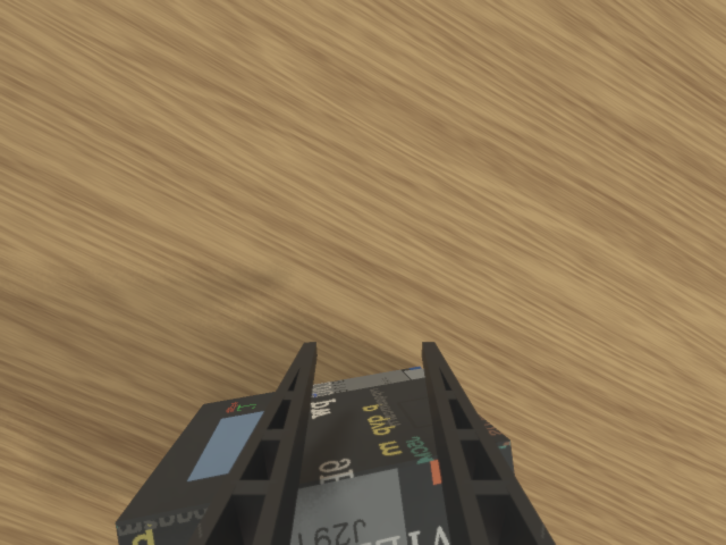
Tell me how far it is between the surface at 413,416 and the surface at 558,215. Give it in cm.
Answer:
13.2 cm
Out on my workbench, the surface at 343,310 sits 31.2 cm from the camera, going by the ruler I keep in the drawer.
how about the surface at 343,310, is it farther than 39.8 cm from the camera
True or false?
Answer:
false
